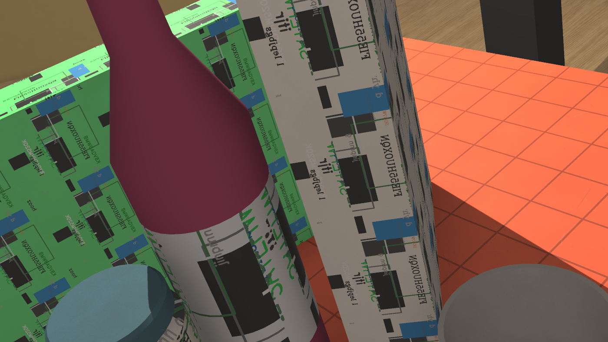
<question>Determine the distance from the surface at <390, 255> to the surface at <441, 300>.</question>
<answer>approximately 11.8 centimeters</answer>
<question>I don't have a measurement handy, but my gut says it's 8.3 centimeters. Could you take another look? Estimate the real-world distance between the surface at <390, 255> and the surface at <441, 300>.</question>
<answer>approximately 11.8 centimeters</answer>
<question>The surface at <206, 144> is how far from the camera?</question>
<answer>approximately 32.1 centimeters</answer>
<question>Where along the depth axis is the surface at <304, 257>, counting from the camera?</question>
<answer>approximately 53.6 centimeters</answer>
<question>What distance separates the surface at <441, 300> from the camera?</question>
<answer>approximately 46 centimeters</answer>
